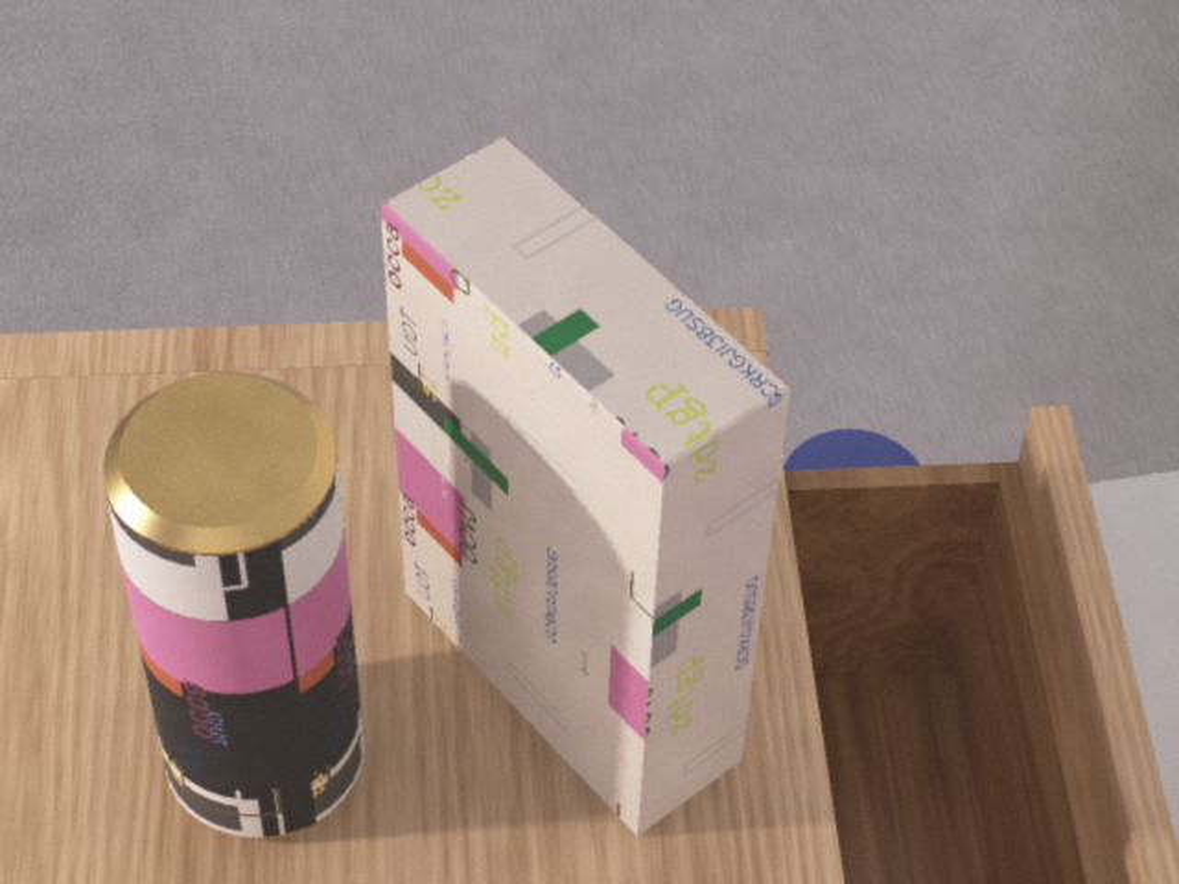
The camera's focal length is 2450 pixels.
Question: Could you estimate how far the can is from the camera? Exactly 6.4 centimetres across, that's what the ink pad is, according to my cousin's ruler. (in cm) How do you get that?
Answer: Actual size ≈ 5.2 cm
Edge pixels: (135, 628), (349, 582)
Apparent size = √((349 − 135)² + (628 − 582)²) = 219 px
Distance from the camera = focal length × actual size / apparent size = 2450 × 5.2 / 219 = 58.2 cm
